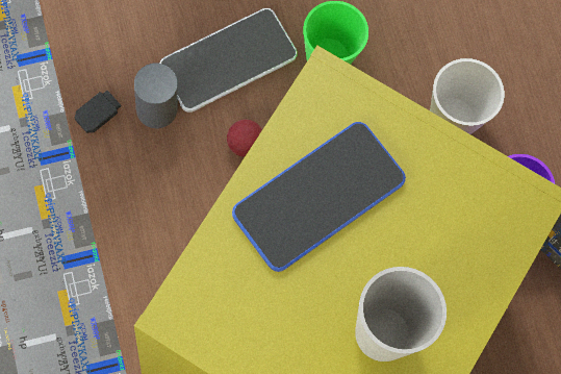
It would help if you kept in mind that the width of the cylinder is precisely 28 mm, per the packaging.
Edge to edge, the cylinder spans 28 mm.
